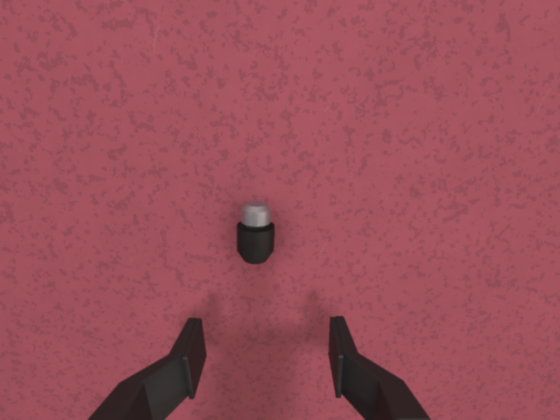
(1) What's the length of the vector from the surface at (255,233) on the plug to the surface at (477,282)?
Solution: ~16 cm.
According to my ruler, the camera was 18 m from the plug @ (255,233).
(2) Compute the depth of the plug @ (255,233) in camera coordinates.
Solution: About 18 cm, going by the photo. Is 18 m a typo?
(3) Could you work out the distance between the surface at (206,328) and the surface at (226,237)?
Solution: ~7 cm.
